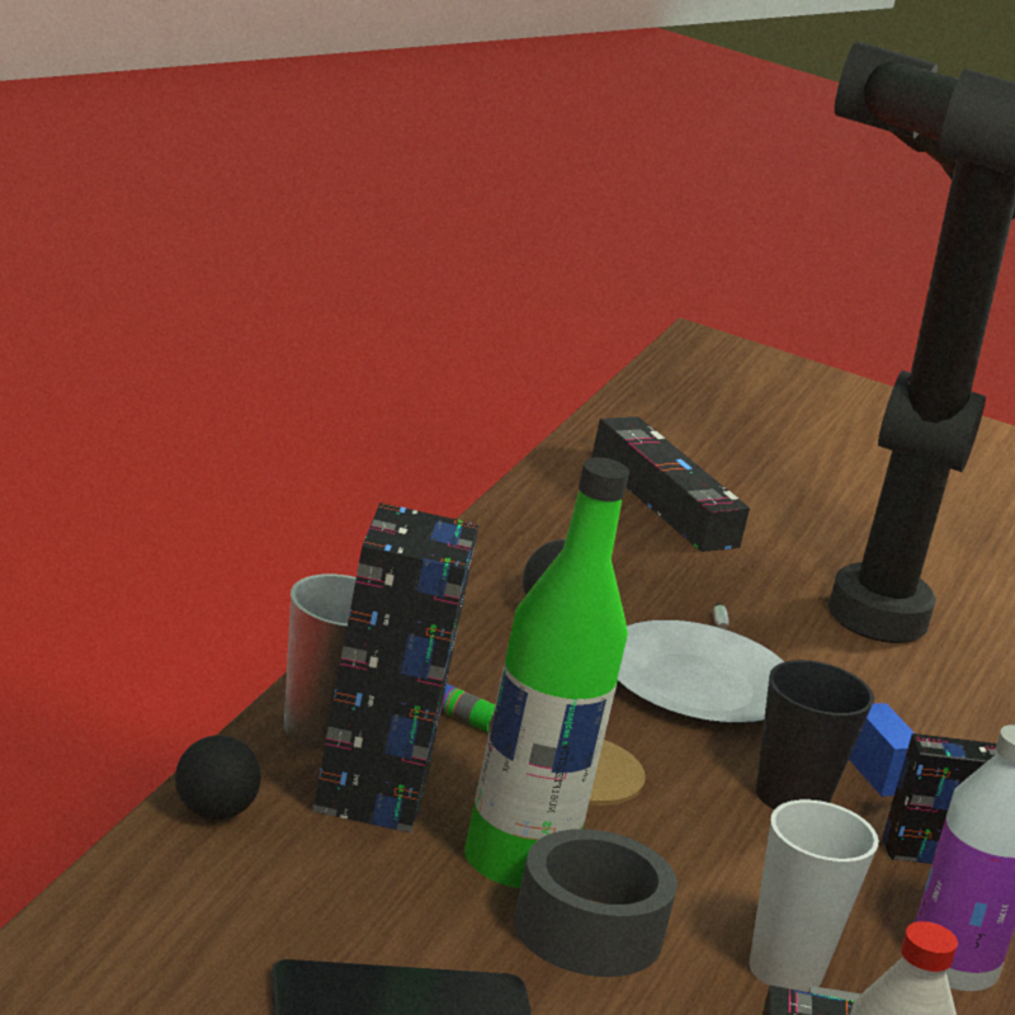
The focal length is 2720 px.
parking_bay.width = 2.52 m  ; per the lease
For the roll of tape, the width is 0.1 m.
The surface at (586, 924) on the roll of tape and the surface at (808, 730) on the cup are 0.28 m apart.
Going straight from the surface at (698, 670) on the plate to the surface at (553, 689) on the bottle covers 0.41 m.
